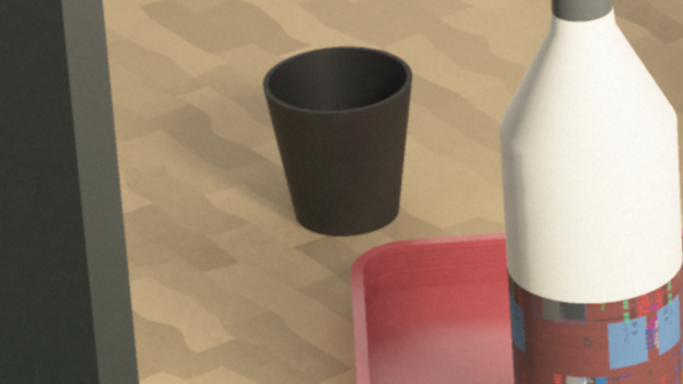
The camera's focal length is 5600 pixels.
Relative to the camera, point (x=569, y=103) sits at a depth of 2.73 meters.
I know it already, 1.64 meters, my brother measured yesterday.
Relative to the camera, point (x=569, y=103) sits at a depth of 1.64 meters.
